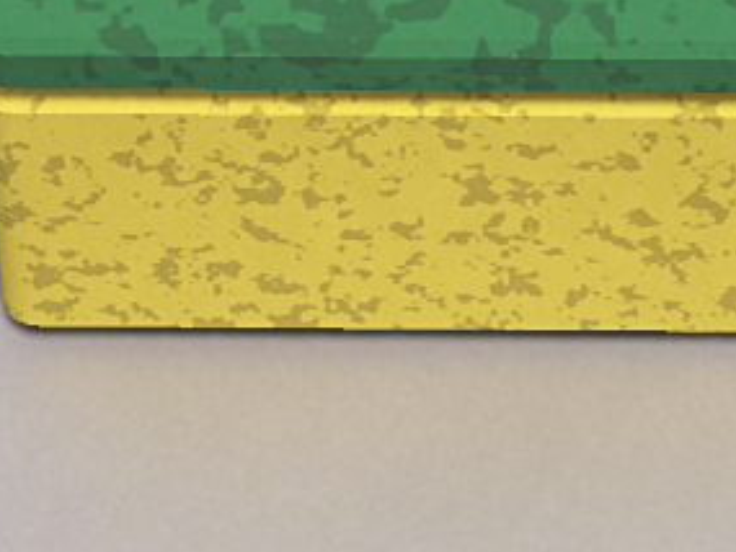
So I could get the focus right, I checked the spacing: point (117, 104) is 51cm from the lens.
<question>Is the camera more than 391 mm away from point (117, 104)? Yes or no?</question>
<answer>Yes.</answer>
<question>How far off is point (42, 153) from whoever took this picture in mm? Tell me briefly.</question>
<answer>It's 514 mm away.</answer>
